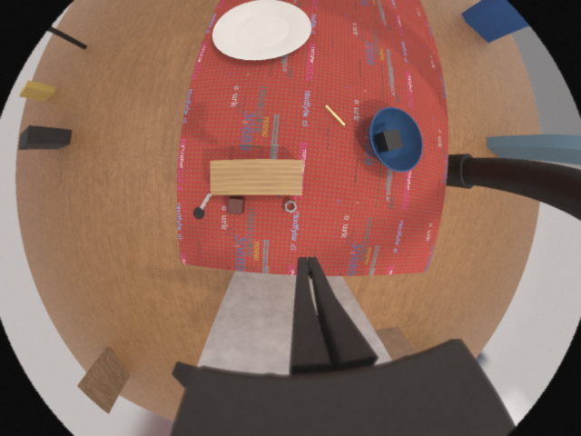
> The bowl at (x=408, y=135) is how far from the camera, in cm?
The depth at the bowl at (x=408, y=135) is 29.9 cm.
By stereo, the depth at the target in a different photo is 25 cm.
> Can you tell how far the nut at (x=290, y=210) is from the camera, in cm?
Seen from the camera, the nut at (x=290, y=210) lies at a depth of 32.3 cm.
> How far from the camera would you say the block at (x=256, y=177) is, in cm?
The camera sees the block at (x=256, y=177) at a depth of 26.8 cm.
